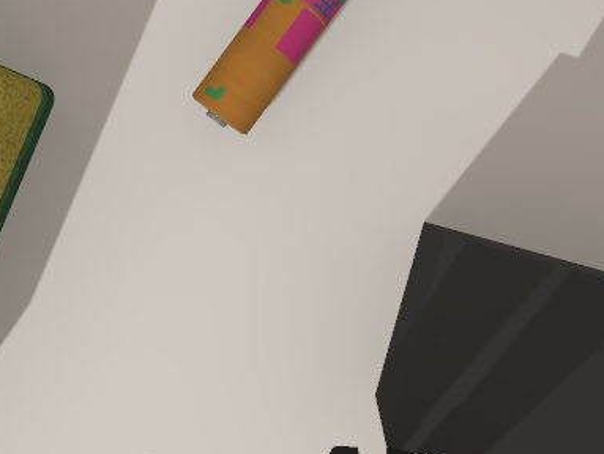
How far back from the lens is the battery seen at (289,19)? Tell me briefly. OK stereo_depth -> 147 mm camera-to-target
That's given as 147 mm.
